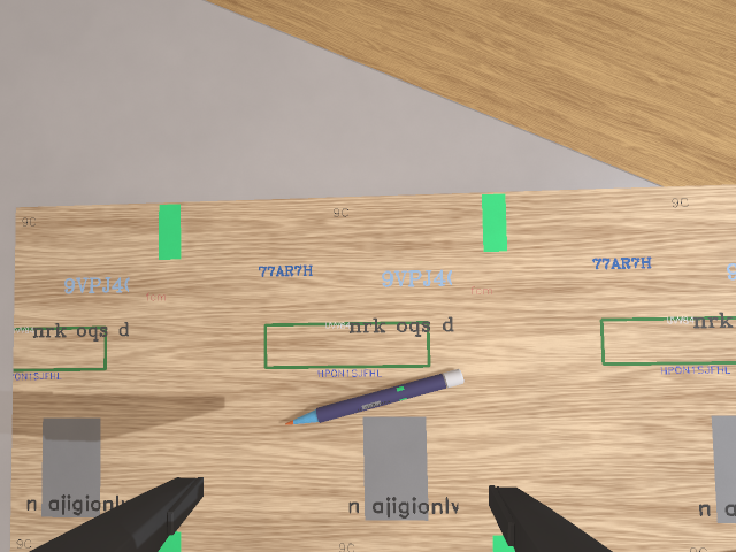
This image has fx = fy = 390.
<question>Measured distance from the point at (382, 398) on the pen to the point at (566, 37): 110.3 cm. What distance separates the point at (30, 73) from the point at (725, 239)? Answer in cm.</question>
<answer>Roughly 56.1 centimetres</answer>
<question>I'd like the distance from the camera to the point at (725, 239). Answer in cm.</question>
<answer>Roughly 28.9 centimetres</answer>
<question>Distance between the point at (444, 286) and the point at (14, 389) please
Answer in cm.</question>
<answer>Roughly 35 centimetres</answer>
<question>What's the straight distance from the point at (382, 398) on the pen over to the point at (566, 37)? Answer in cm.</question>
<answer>110.3 centimetres</answer>
